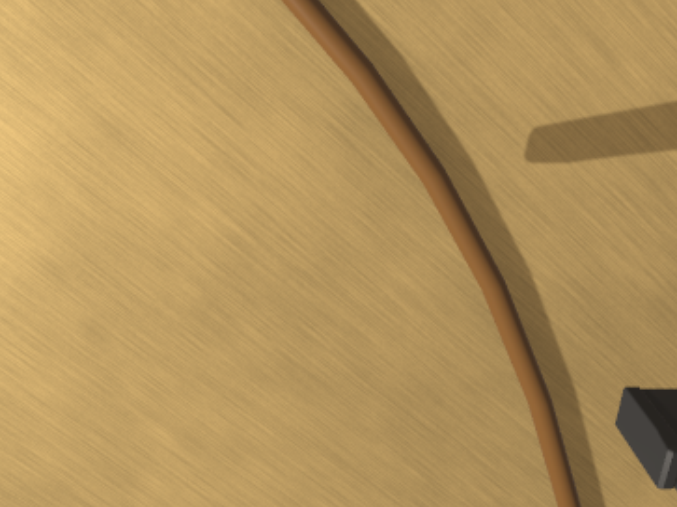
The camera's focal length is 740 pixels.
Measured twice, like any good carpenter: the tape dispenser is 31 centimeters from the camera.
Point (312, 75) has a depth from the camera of 16.4 centimeters.
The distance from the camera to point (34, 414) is 19.2 centimeters.
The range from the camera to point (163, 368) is 18.9 centimeters.
